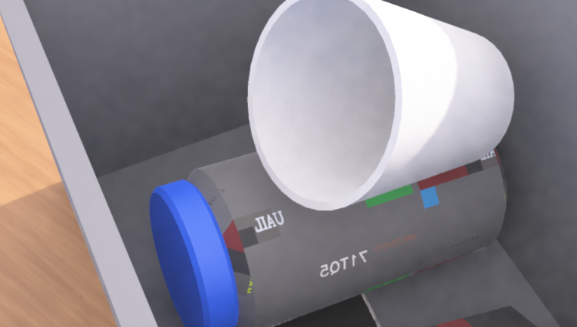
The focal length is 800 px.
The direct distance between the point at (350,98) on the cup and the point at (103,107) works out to 13 cm.
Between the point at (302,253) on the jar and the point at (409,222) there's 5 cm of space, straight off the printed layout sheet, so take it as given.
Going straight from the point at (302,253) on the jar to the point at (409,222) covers 5 cm.
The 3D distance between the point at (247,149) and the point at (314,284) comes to 13 cm.
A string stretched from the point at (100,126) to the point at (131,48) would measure 5 cm.
